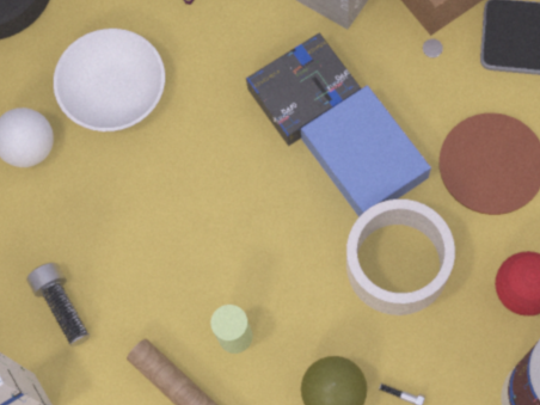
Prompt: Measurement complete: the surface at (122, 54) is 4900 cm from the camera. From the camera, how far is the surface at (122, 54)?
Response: I think there's been a mix-up: it looks like 107 cm, not 4900 cm.

